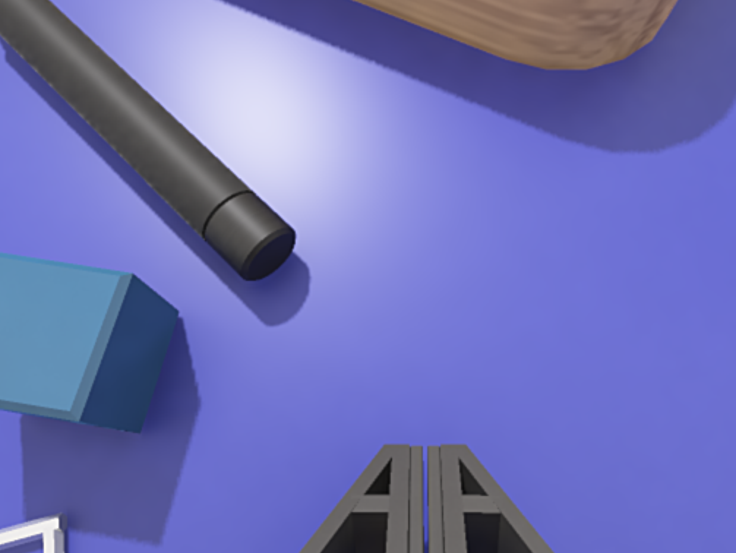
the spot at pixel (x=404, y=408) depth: 12.2 cm
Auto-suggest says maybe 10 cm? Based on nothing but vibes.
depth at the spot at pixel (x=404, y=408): 12.2 cm
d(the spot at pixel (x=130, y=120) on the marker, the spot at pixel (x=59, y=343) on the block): 5.7 cm
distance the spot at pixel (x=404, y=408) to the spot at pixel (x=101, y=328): 6.3 cm
